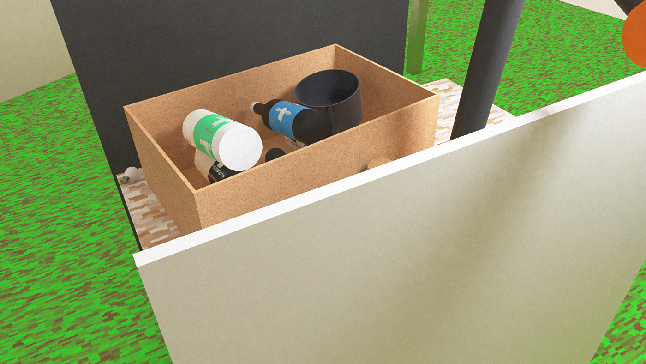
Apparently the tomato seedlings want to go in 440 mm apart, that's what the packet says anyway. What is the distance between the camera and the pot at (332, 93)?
Roughly 1329 mm.

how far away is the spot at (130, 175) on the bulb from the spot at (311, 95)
Roughly 513 mm.

